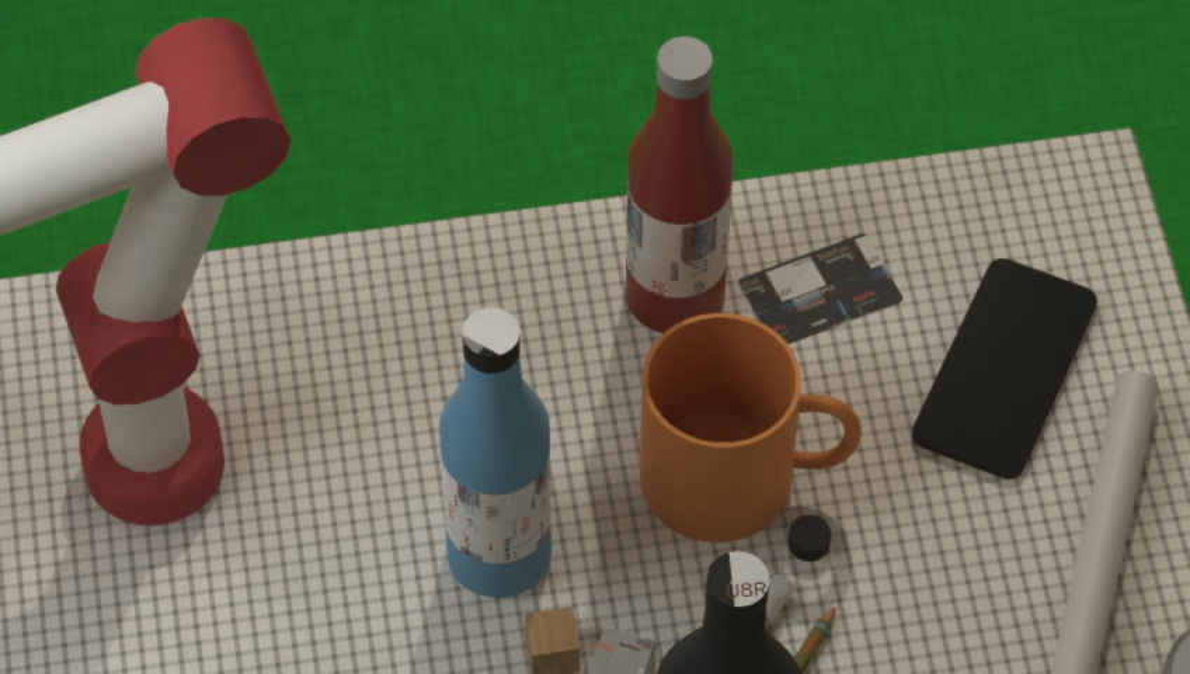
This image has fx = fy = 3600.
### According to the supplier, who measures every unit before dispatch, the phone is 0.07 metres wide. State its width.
0.07 metres

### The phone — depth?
2.16 metres

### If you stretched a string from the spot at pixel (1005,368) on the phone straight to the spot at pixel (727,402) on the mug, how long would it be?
0.17 metres

